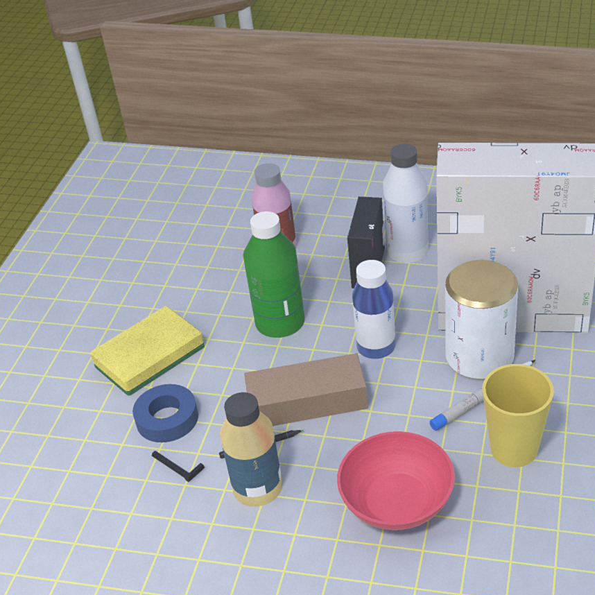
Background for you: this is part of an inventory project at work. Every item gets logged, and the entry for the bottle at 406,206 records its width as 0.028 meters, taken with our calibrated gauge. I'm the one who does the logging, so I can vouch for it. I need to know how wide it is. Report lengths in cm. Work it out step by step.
Actual span = 2.8 cm, as given
Answer: 2.8 cm
